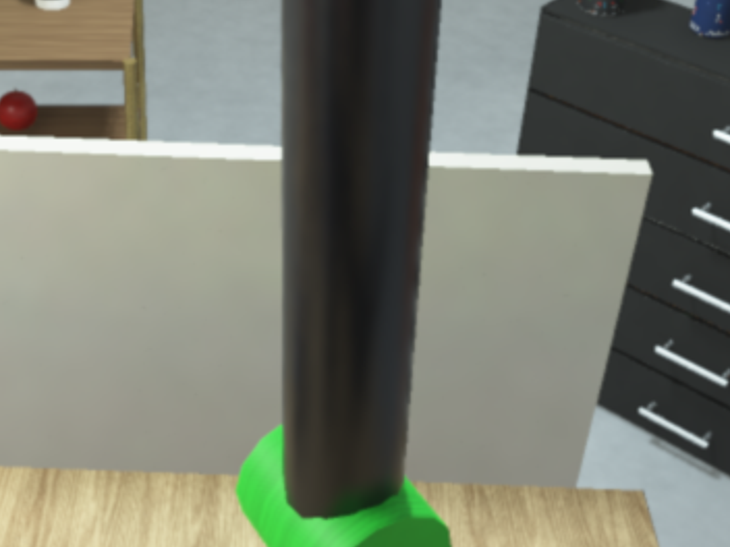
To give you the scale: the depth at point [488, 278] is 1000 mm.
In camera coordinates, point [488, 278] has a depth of 1000 mm.
